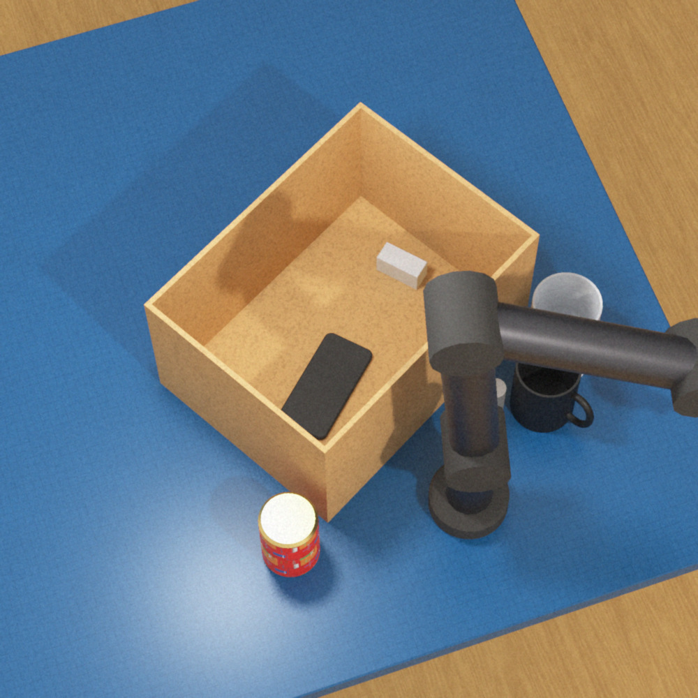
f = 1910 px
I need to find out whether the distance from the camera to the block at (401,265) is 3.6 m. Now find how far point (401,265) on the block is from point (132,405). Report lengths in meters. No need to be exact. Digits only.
0.4
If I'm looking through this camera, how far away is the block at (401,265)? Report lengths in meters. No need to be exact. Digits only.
2.6
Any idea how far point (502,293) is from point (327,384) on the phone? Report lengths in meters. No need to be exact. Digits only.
0.3
